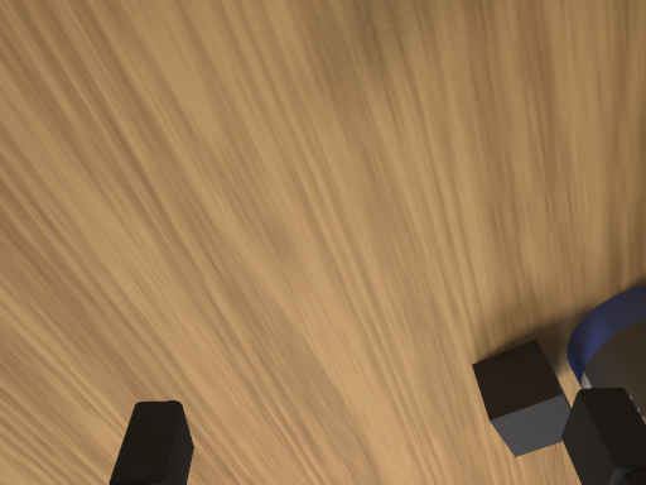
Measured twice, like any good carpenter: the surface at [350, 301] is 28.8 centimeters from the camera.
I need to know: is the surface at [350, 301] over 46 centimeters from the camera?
No
